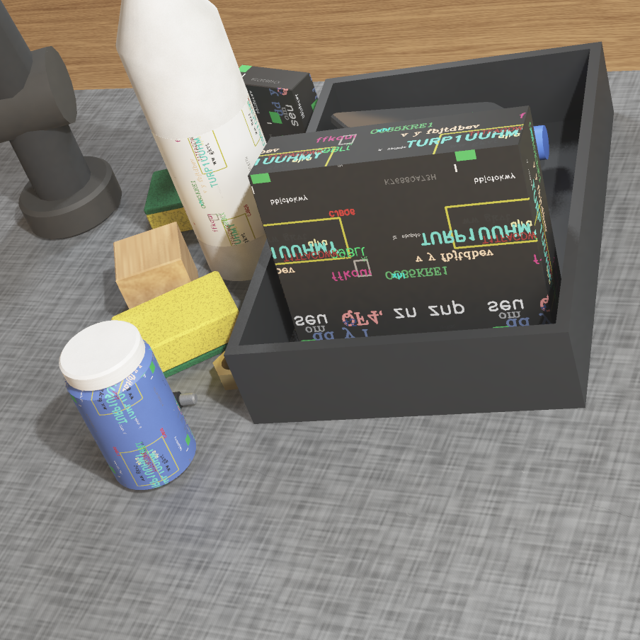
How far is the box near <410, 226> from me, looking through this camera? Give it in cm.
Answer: Measured from the camera, the box near <410, 226> is 103.4 cm away.
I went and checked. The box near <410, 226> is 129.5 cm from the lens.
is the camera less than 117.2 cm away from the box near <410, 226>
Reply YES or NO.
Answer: NO
